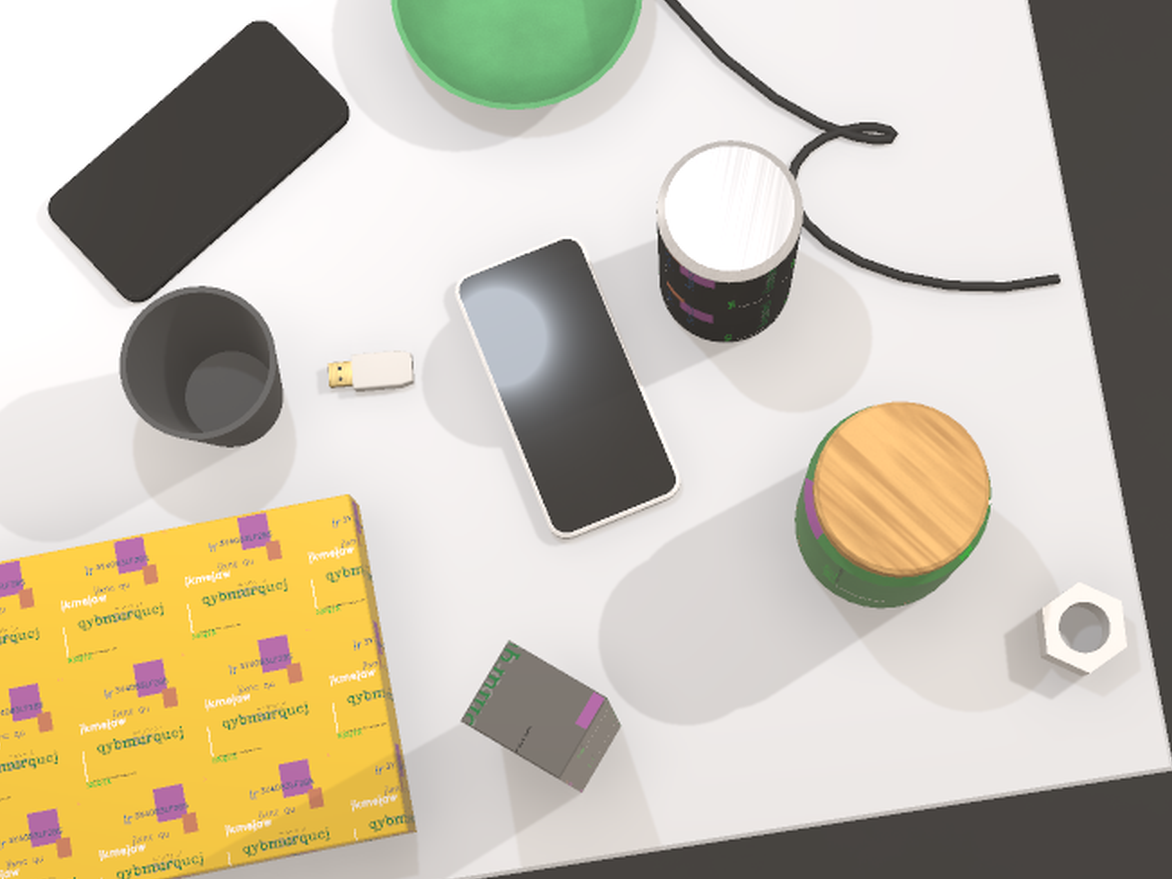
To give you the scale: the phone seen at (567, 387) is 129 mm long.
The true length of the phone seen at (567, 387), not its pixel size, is 129 mm.
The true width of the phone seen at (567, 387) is 62 mm.
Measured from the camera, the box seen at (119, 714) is 905 mm away.
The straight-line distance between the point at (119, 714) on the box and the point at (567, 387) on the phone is 241 mm.
